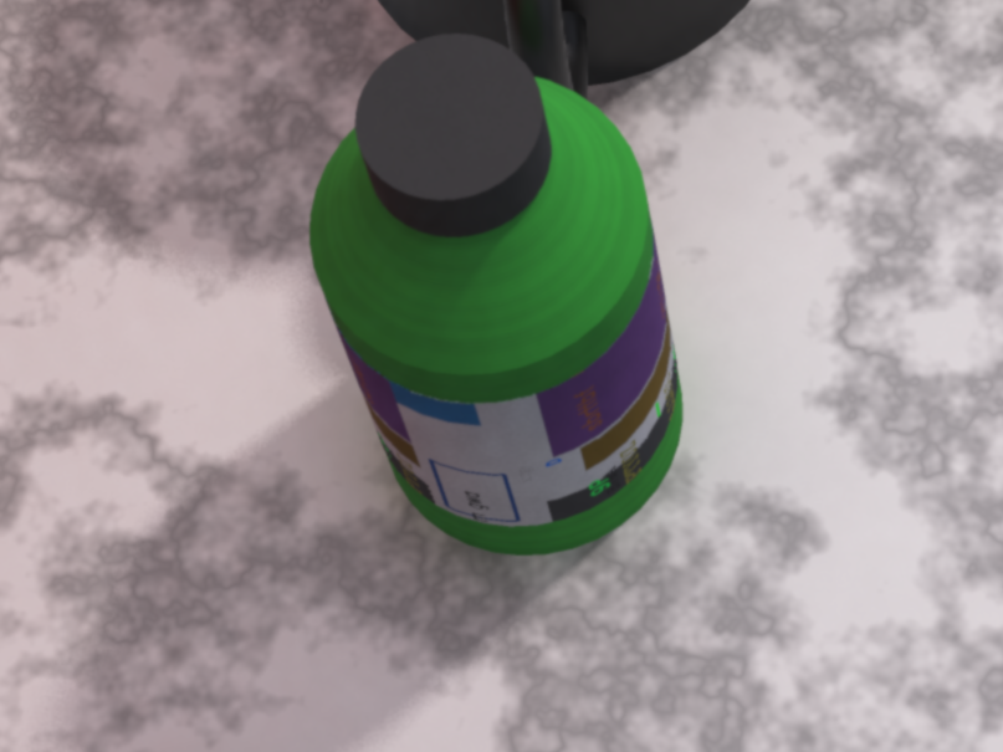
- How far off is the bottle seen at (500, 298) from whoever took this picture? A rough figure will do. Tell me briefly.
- Maybe 53 centimeters.
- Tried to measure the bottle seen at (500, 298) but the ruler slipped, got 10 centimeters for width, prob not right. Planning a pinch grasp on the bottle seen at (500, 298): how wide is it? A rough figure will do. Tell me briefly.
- About 6 centimeters.
